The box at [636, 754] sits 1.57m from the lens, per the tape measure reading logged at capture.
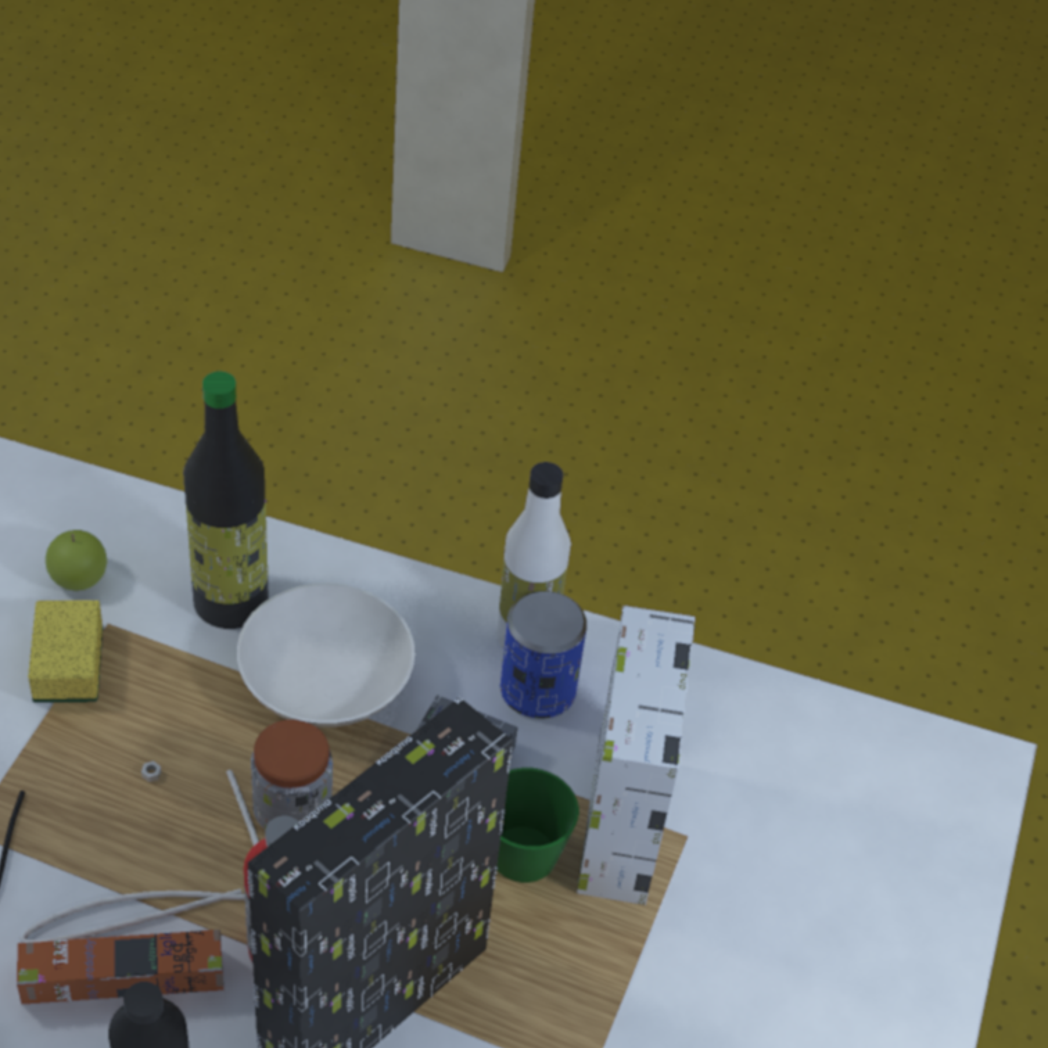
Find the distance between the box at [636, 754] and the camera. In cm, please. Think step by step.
Distance from the camera ~ 157.0 cm (your figure)
So the depth is 157.0 cm.
